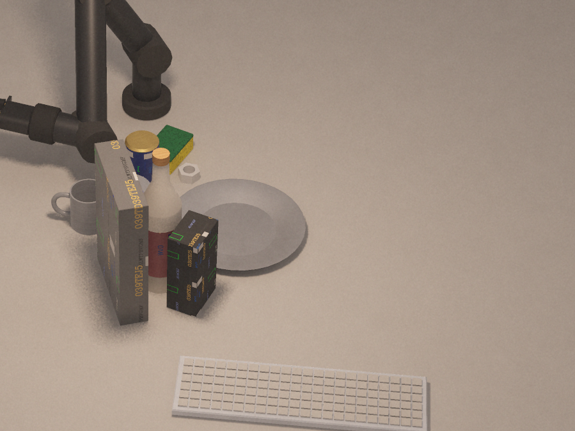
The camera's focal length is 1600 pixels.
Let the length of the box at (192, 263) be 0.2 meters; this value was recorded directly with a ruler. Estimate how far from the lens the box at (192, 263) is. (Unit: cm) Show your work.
Physical size = 20.0 cm (given)
Edge pixels: (189, 314), (193, 211)
Size in the image = sqrt((193 - 189)^2 + (314 - 211)^2) = 103 px
Distance = focal length * physical size / size in the image = 1600 * 20.0 / 103 = 310.7 cm
